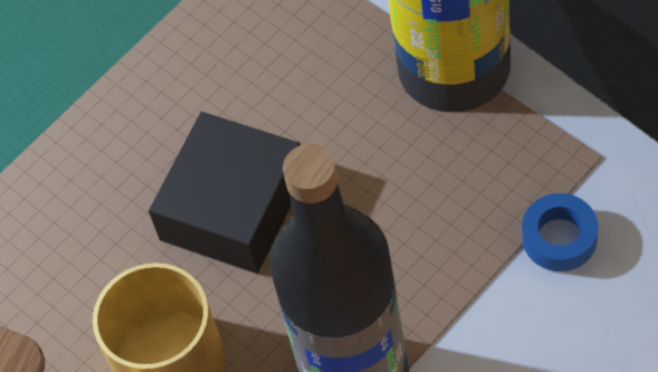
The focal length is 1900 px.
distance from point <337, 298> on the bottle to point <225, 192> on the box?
It comes to 241 mm.
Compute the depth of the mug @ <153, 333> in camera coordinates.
That's 1384 mm.
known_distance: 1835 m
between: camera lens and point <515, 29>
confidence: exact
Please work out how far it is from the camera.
That 1835 m doesn't fit this picture. I'd estimate 1835 mm.
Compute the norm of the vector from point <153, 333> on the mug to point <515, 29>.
I'd say 605 mm.
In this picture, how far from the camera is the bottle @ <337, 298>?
Estimated at 1168 mm.
